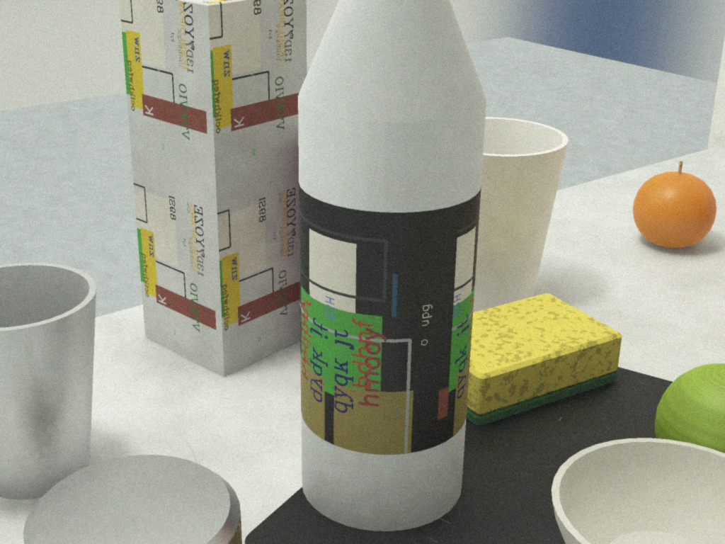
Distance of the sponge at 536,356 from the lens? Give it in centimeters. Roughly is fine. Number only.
54

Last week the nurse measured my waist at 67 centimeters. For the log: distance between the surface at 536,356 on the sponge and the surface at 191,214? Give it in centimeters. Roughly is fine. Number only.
20

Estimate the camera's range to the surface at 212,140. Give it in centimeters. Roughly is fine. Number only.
52

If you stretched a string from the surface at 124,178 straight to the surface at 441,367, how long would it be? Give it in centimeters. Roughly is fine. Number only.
356

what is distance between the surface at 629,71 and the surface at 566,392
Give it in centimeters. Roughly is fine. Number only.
546

